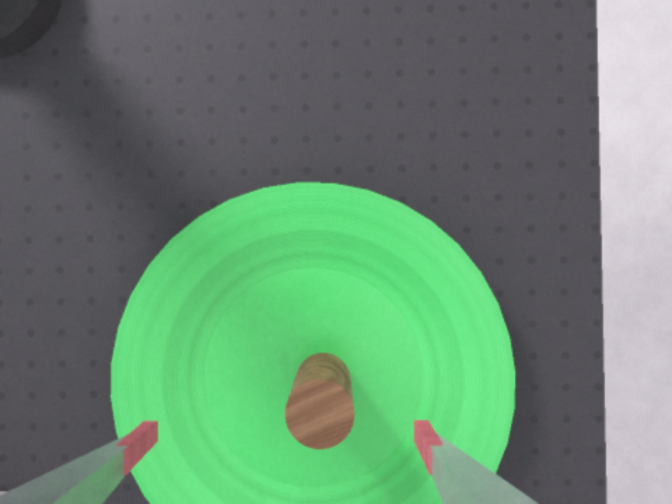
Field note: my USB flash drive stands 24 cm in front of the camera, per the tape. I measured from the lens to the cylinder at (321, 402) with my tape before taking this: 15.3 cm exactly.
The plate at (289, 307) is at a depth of 19.4 cm.
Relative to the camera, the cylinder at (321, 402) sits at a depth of 15.3 cm.
